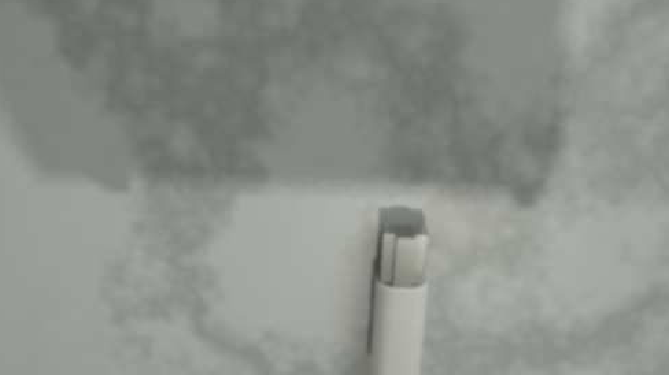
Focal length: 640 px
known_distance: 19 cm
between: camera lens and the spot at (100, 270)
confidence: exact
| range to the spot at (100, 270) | 19 cm |
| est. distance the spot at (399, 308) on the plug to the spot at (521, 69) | 7.1 cm |
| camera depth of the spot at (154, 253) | 18.7 cm |
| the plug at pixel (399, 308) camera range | 17.6 cm |
